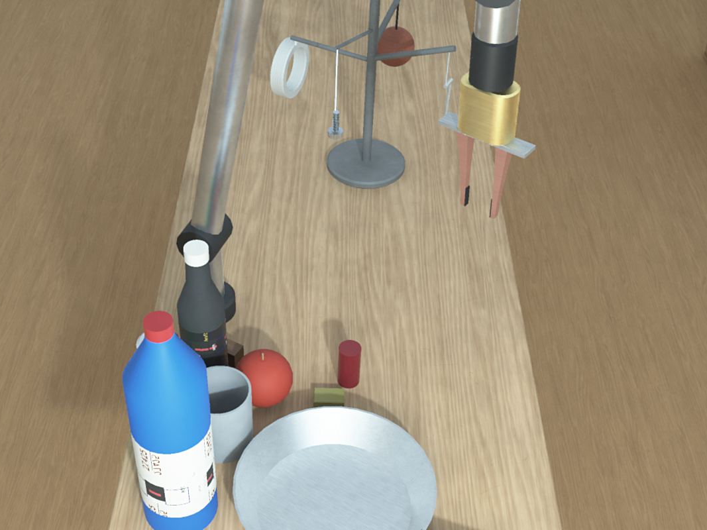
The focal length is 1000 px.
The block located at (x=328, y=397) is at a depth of 132.2 cm.
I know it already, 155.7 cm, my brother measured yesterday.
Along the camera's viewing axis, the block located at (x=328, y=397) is 155.7 cm out.
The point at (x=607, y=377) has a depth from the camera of 263 cm.
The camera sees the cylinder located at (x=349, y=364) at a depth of 155.5 cm.
